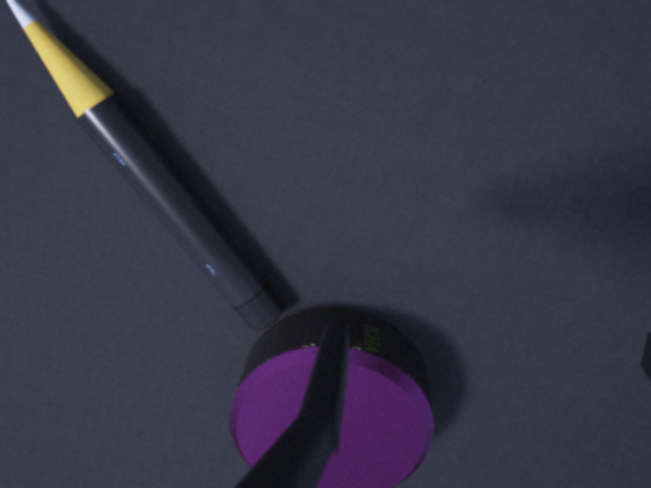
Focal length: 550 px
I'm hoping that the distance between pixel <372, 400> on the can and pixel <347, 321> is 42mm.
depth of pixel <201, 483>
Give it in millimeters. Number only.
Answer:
293
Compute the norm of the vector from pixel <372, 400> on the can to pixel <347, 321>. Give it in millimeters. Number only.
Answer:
33
